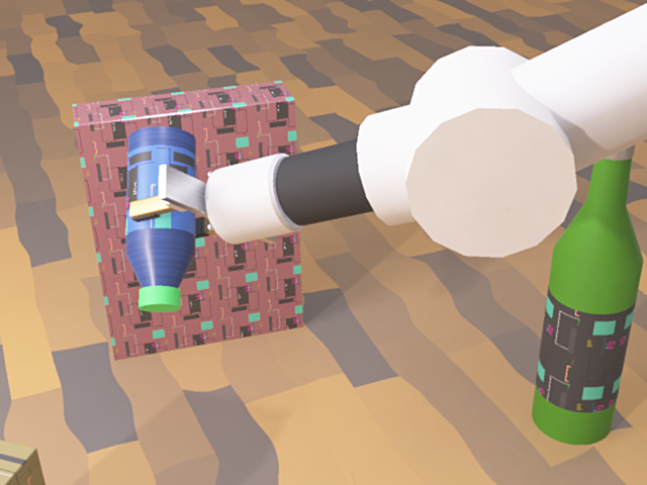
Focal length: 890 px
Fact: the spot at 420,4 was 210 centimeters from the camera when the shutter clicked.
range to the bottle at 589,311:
76 centimeters
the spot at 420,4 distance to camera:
210 centimeters
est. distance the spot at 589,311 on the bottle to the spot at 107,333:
52 centimeters
